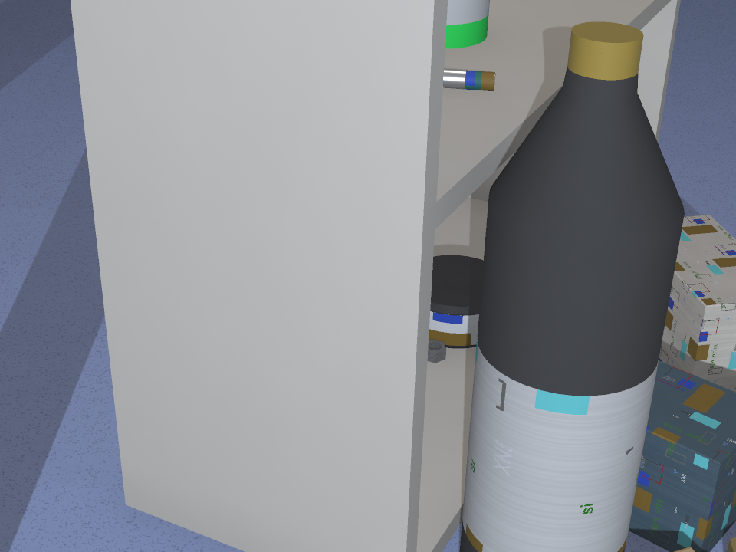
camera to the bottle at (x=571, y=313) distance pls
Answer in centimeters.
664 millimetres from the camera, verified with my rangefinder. 66.4 centimeters
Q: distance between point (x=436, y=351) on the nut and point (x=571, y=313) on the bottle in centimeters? 40.5 centimeters
